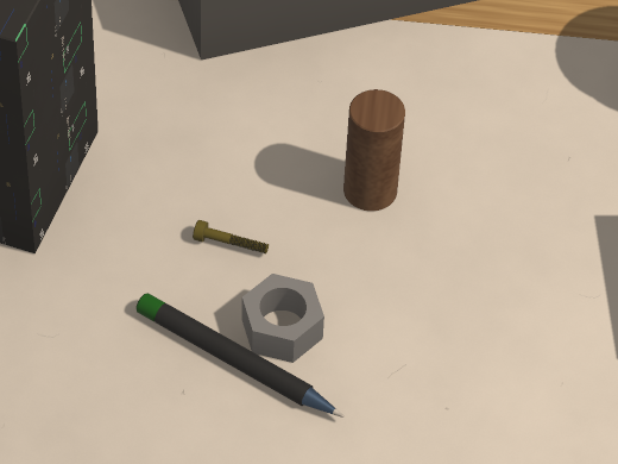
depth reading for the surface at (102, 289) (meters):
1.28
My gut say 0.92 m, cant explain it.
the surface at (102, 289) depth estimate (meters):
1.28
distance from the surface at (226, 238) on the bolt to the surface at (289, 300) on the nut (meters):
0.05
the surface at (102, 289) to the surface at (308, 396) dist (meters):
0.13
